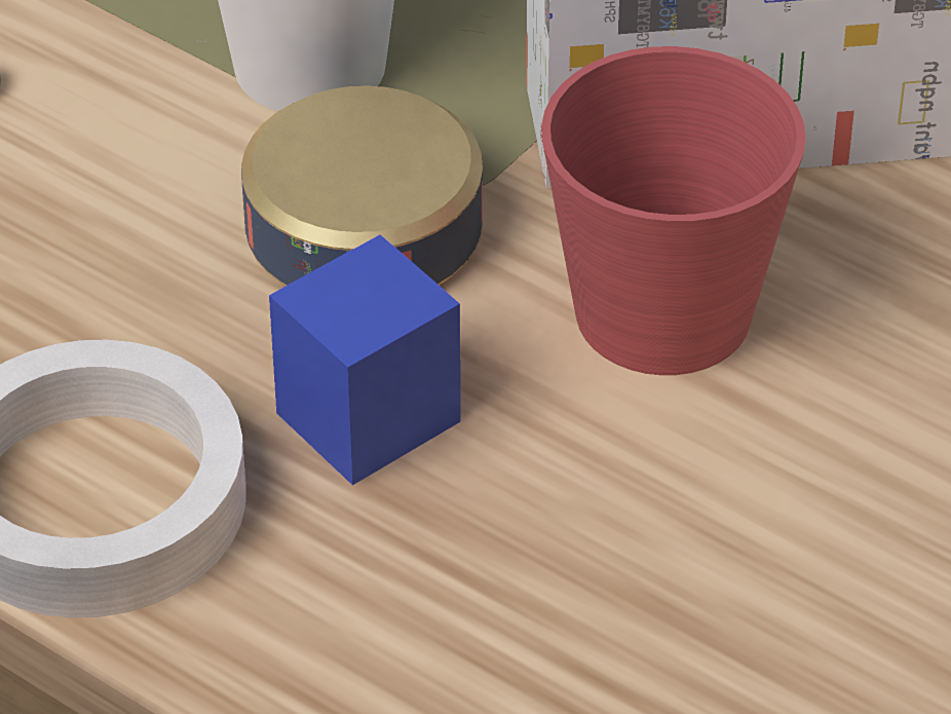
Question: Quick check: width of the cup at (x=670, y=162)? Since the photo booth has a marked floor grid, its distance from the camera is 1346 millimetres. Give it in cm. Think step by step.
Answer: Depth = 134.6 cm (given)
Endpoints: (549, 172), (774, 242)
Apparent span = √((774 − 549)² + (242 − 172)²) = 236 px
Focal length ≈ 3210 px
Actual span = depth × apparent span / focal length = 134.6 × 236 / 3210 = 9.9 cm
